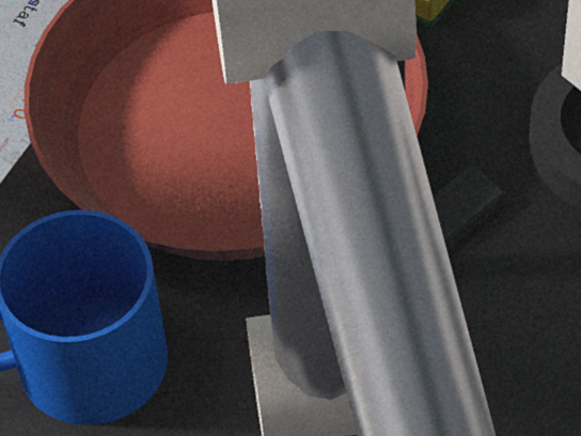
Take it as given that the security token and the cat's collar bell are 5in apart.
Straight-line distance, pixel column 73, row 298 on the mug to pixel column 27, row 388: 3in.
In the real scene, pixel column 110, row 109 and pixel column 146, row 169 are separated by 2in, point to point.
